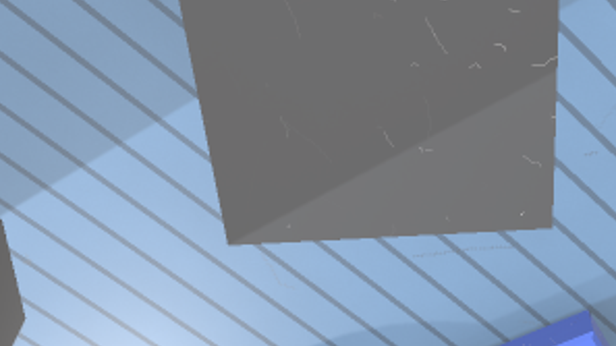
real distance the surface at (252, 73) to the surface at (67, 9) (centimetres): 10.1
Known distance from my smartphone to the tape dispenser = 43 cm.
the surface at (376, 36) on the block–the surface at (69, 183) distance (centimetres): 14.1
